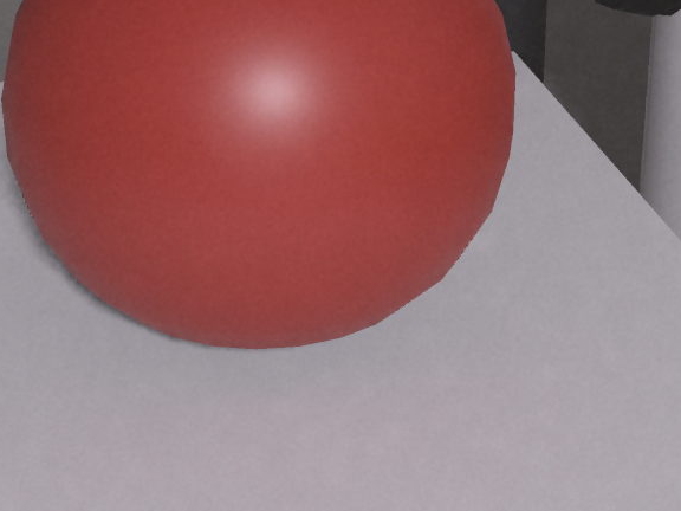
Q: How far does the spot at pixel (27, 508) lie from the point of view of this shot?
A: 21.8 cm
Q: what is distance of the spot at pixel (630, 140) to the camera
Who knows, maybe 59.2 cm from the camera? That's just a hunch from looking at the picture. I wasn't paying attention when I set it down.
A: 91.3 cm
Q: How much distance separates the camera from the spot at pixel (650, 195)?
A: 69.5 cm
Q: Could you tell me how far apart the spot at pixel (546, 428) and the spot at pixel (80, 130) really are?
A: 7.4 cm
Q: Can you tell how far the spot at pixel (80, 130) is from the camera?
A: 21.9 cm
